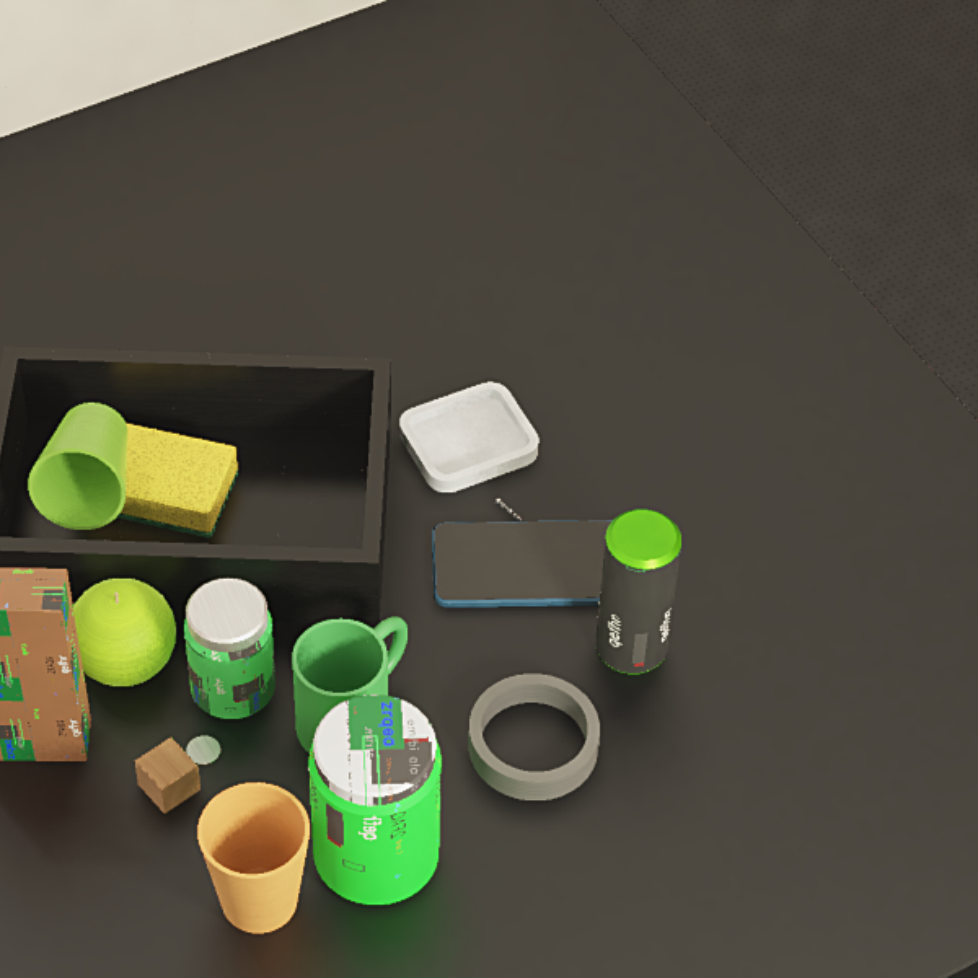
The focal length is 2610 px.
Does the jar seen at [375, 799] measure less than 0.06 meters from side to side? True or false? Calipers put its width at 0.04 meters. True
